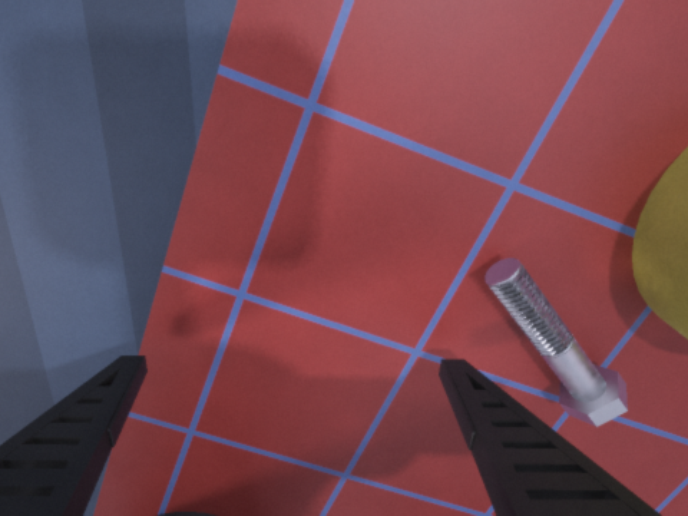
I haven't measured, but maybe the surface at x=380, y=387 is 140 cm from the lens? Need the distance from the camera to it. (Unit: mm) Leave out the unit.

118

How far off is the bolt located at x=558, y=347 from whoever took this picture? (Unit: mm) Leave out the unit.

104

